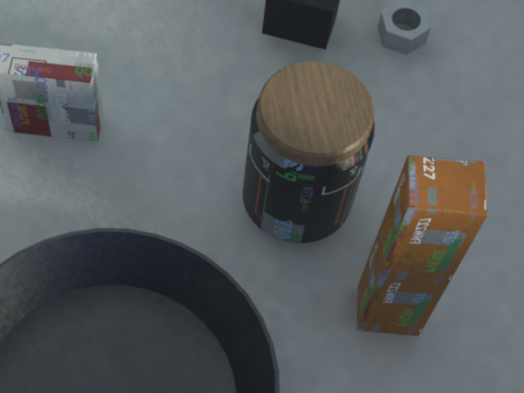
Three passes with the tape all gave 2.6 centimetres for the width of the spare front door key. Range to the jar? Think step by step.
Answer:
Actual span ≈ 8.4 cm
Edges: (249, 134), (363, 169)
Span in pixels = √((363 - 249)² + (169 - 134)²) = 119 px
Focal length ≈ 1000 px
Distance from the camera = focal length × actual span / span in pixels = 1000 × 8.4 / 119 = 70.6 cm
